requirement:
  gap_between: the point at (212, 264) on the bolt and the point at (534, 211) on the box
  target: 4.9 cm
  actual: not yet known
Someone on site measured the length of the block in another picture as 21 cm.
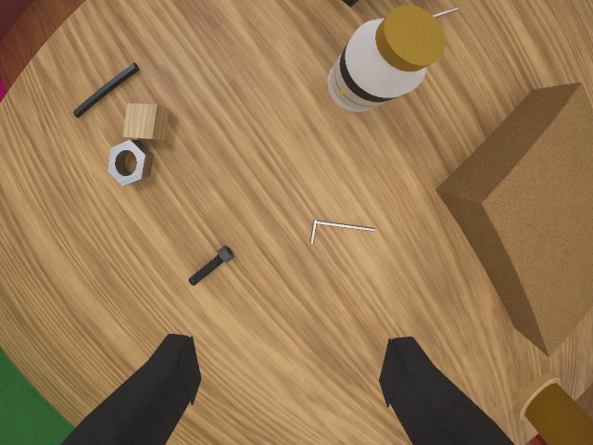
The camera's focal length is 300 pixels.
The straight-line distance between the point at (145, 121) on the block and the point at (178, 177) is 5.3 cm.
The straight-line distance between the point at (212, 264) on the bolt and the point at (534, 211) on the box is 25.4 cm.
